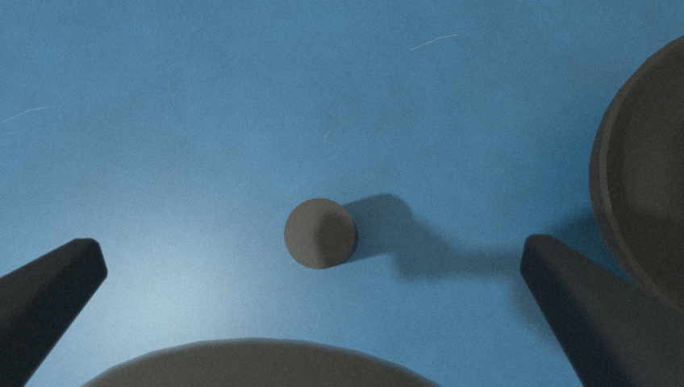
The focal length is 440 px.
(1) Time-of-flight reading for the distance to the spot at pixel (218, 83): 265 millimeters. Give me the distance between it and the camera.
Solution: 265 millimeters
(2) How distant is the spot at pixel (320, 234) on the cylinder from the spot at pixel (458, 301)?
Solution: approximately 93 millimeters
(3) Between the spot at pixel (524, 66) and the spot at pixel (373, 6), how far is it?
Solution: approximately 96 millimeters
